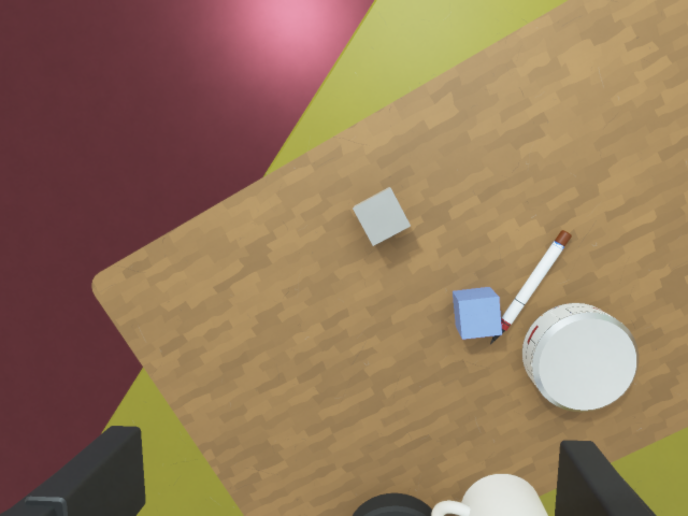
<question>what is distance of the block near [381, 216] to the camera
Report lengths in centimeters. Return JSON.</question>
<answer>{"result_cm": 35}</answer>
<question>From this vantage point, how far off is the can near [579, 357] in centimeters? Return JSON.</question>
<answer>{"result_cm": 35.5}</answer>
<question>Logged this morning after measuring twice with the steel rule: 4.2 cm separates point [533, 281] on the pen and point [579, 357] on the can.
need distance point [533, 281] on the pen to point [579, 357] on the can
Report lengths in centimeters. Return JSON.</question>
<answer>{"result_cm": 4.2}</answer>
